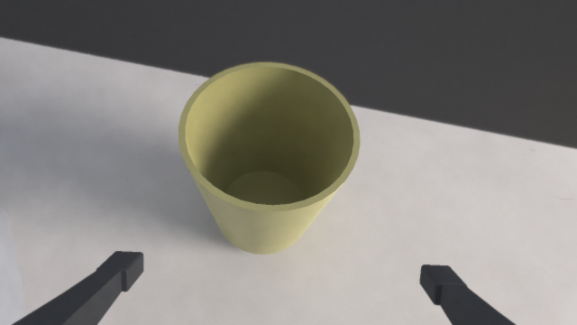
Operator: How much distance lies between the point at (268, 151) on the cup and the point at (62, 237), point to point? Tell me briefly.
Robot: It's about 13 cm.
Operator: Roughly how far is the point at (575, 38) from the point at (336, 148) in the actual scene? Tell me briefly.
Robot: I get 146 cm.
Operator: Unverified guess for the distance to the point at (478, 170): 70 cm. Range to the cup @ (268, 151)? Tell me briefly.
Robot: Close to 27 cm.
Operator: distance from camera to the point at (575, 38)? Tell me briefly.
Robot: The depth is 133 cm.
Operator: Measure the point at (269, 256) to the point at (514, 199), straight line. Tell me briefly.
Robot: approx 17 cm
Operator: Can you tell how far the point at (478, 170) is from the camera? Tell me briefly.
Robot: It's about 30 cm away.
